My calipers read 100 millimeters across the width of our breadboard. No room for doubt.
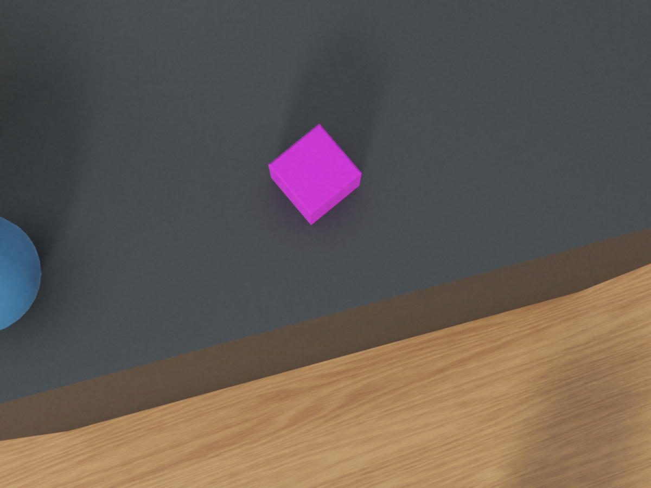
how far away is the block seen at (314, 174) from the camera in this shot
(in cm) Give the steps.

Real size ≈ 2.4 cm
Endpoints: (287, 196), (342, 150)
Size in pixels = √((342 - 287)² + (196 - 150)²) = 72 px
Focal length ≈ 1030 px
Depth = focal length × real size / size in pixels = 1030 × 2.4 / 72 = 34.3 cm
